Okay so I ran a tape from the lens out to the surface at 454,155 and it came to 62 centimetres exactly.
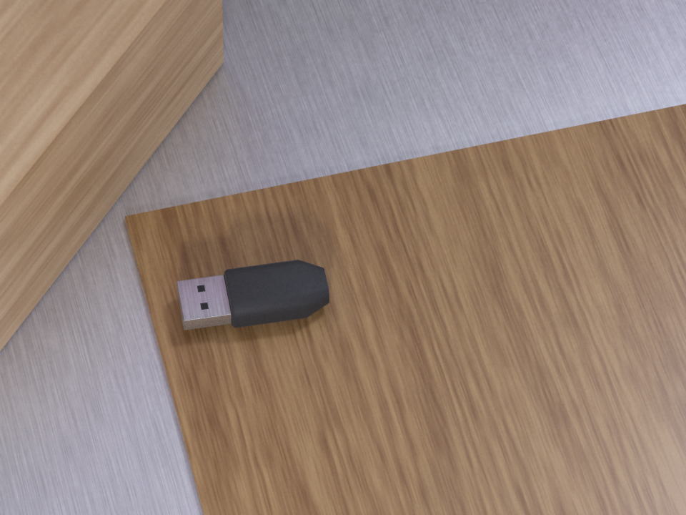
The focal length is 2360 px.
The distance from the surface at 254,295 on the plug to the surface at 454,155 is 7 centimetres.
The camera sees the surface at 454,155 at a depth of 62 centimetres.
